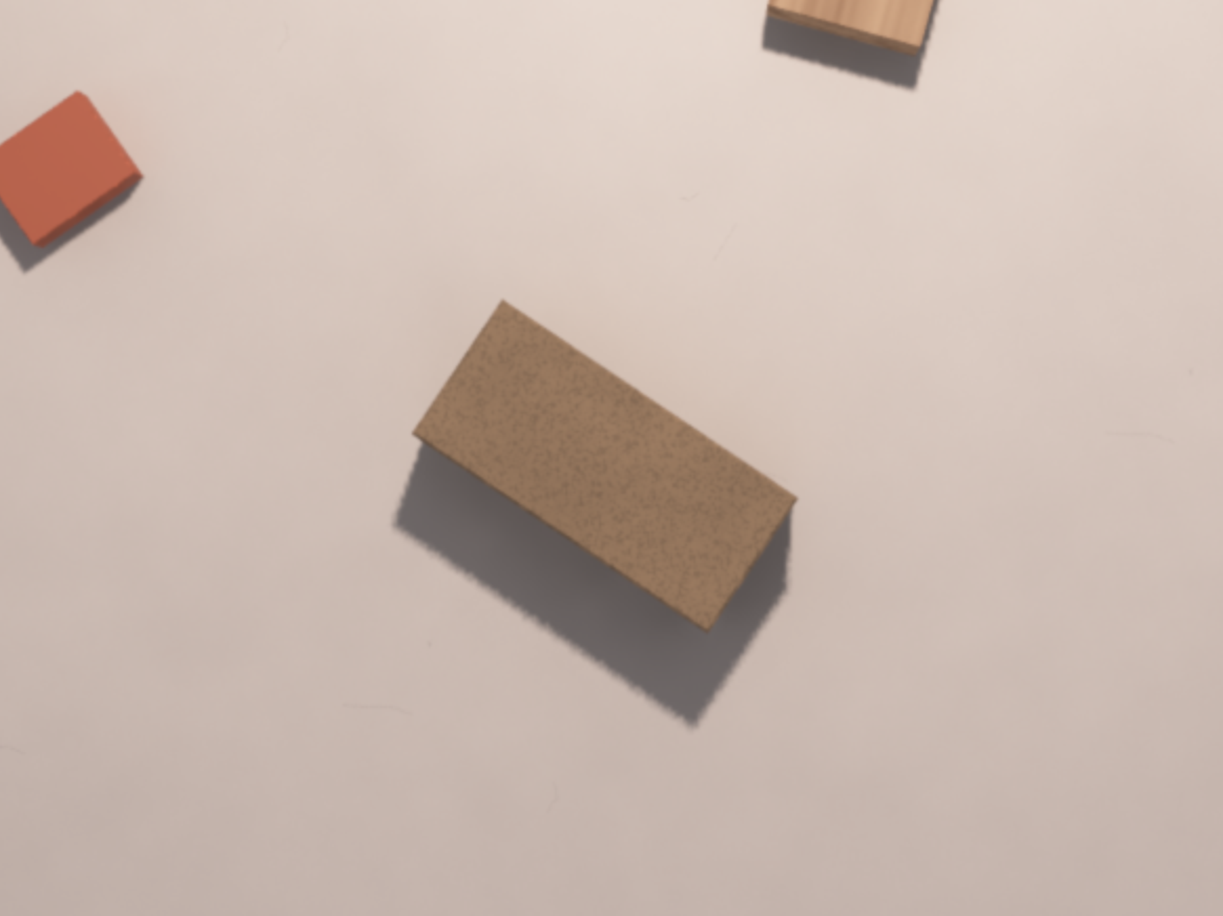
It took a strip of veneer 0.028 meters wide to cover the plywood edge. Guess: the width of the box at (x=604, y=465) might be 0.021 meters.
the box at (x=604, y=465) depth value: 0.727 meters
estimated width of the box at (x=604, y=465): 0.037 meters
